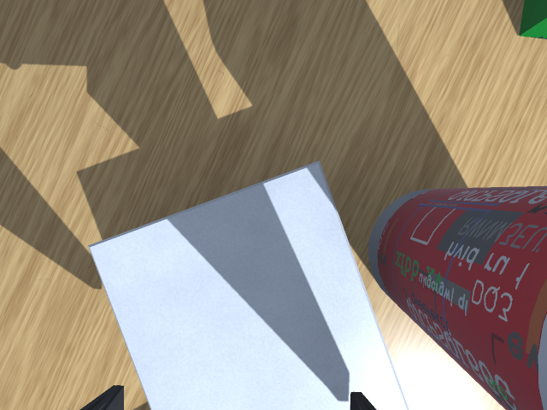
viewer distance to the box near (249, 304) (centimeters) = 11.9
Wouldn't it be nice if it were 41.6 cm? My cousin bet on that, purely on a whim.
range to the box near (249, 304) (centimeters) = 11.9
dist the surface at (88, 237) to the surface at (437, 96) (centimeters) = 16.2
